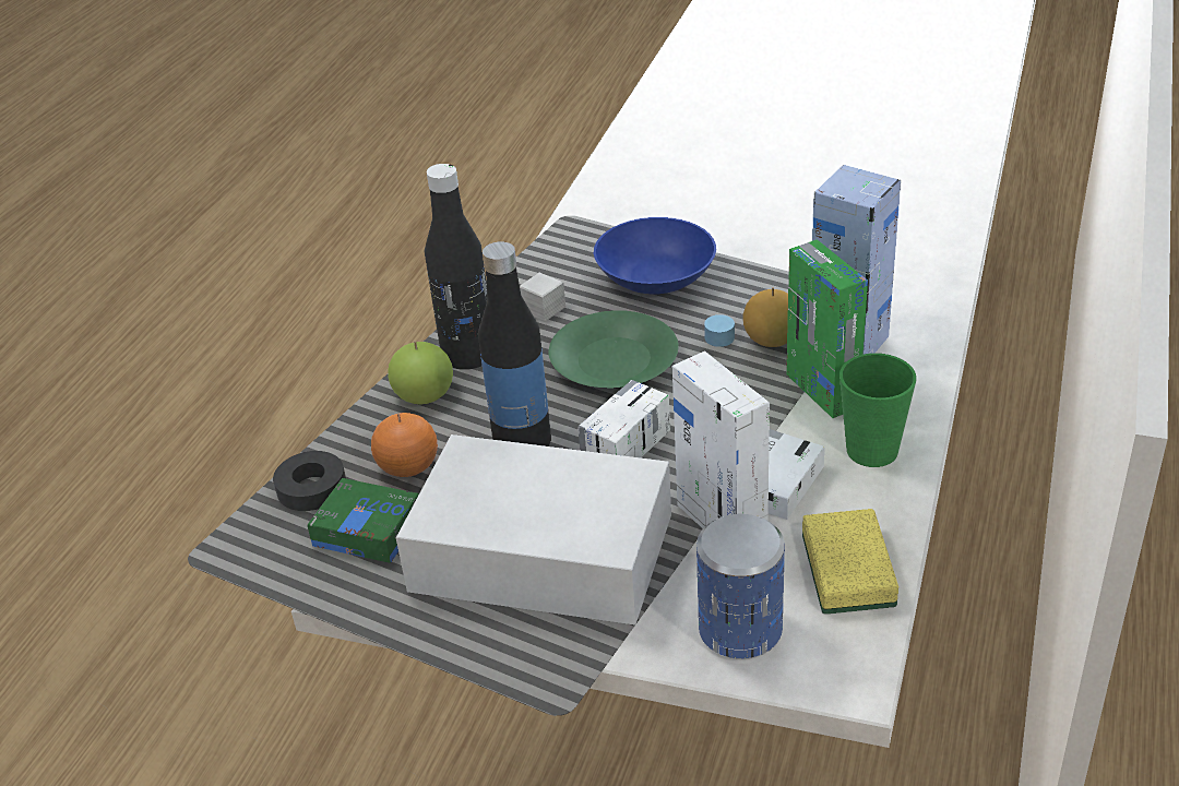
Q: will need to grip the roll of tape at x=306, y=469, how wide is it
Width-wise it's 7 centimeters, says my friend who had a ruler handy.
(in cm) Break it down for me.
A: Actual size ≈ 7.0 cm (your figure)
So the width is 7.0 cm.
